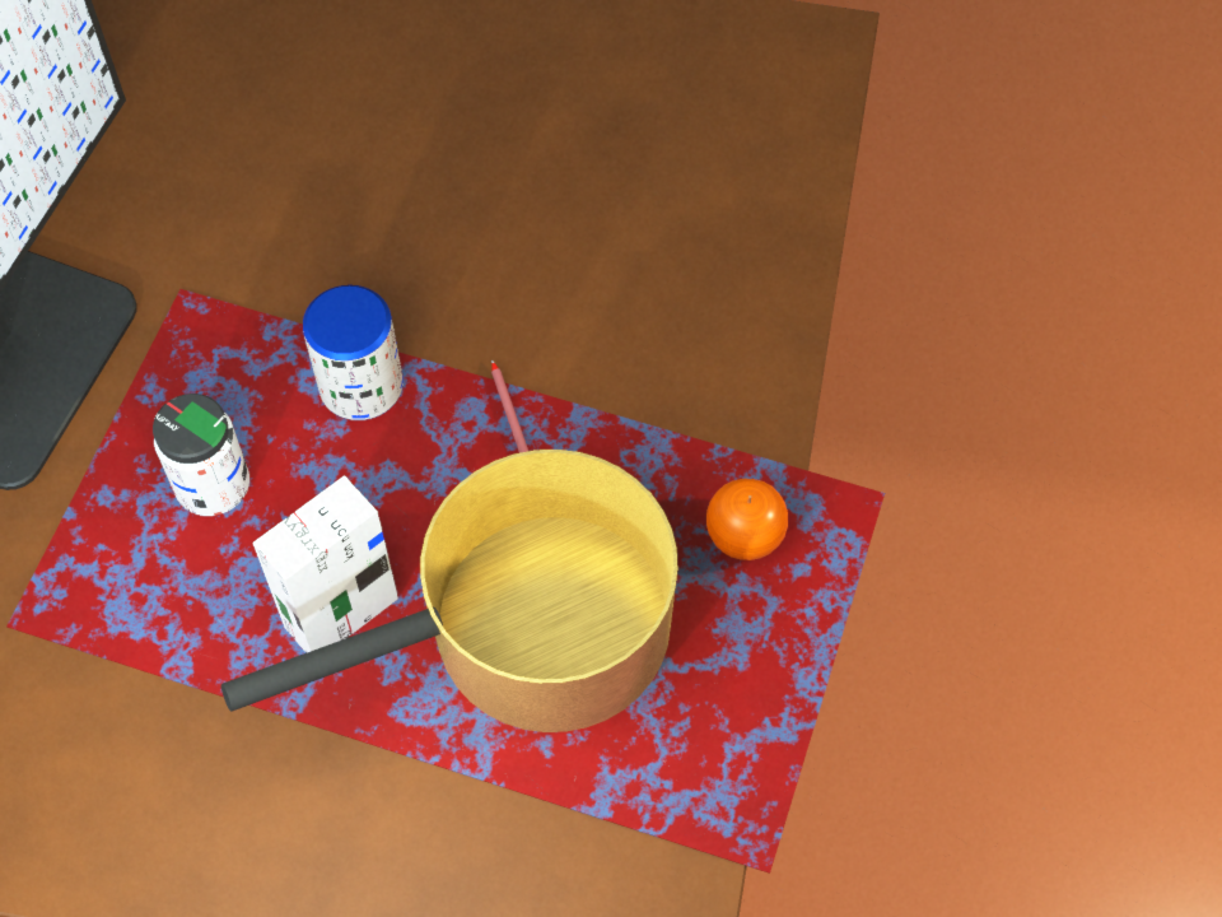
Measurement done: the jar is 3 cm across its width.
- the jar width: 3 cm.
